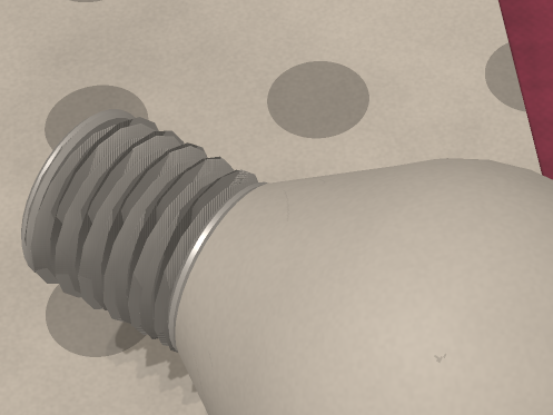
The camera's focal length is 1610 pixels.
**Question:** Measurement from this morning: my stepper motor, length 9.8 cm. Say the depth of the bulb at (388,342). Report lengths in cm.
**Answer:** approx. 17.3cm

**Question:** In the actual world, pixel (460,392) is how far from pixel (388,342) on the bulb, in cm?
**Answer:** approx. 0.9cm

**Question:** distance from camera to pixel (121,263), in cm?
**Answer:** approx. 20.7cm

